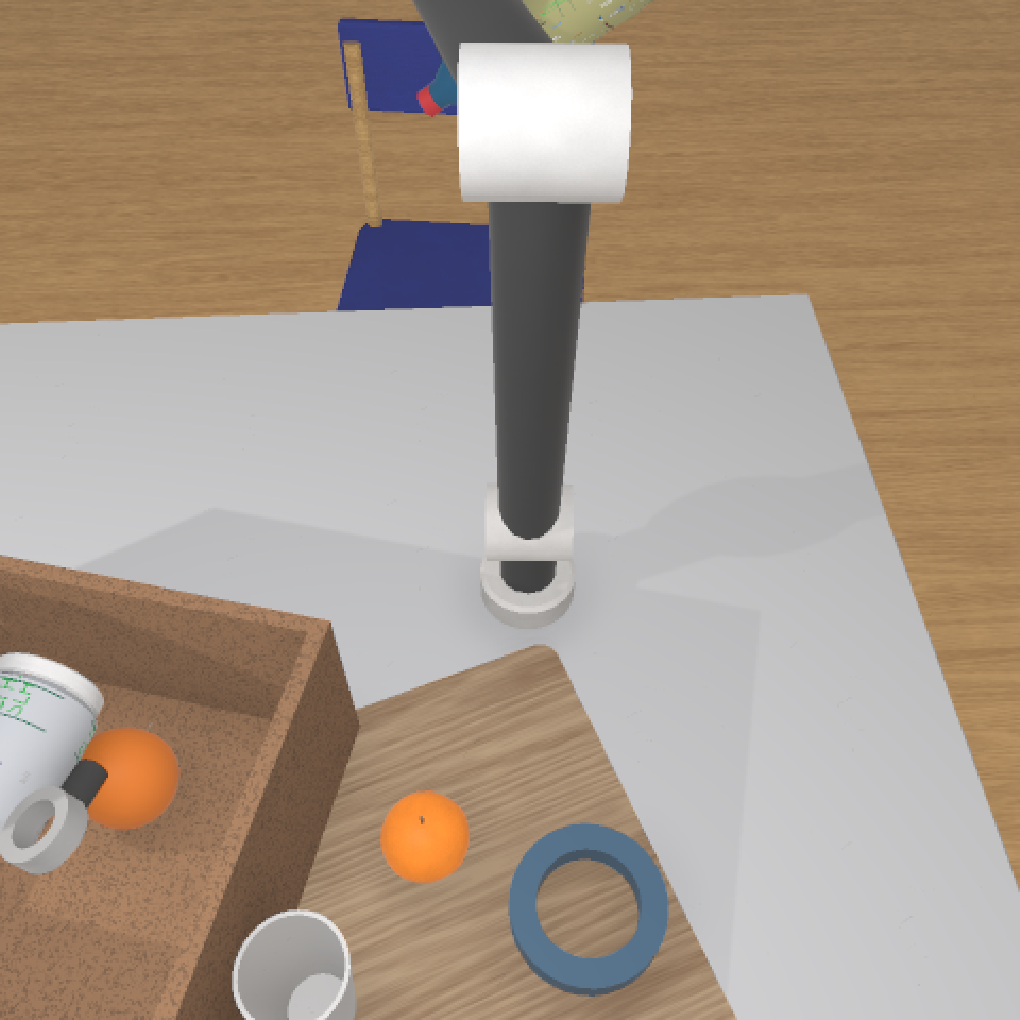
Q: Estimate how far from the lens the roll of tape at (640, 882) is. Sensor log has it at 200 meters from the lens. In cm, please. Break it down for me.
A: 200 meters can't be right, so I'll go by the picture.
Physical size ≈ 11.3 cm
Edge pixels: (511, 910), (668, 910)
Size in the image = 668 - 511 = 157 px
Focal length ≈ 990 px
Distance = focal length * physical size / size in the image = 990 * 11.3 / 157 = 71.3 cm
